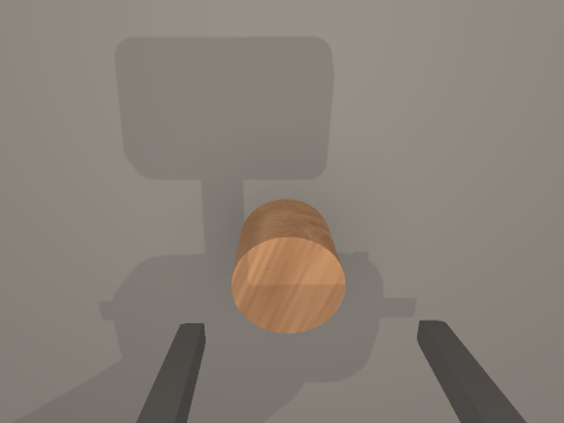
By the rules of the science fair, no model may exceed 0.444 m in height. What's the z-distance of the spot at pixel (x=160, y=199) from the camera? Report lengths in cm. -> About 15 cm.
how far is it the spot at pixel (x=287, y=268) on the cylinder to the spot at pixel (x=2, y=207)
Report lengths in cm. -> About 12.8 cm.
